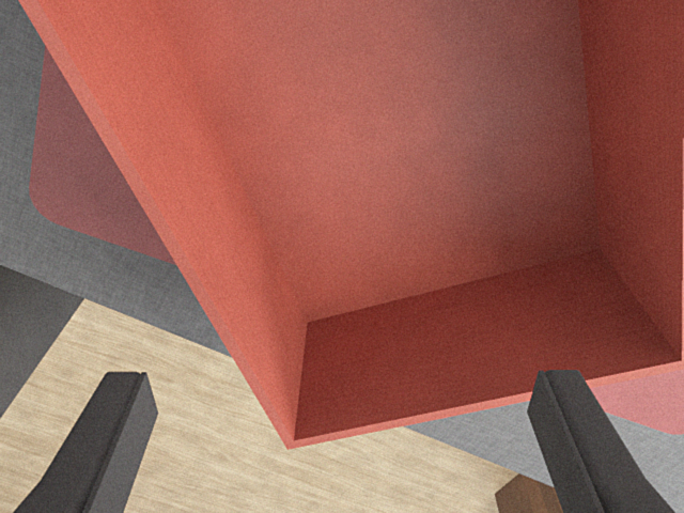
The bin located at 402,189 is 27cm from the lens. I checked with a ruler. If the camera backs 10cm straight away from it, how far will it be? 37cm
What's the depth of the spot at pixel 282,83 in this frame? 24.3cm
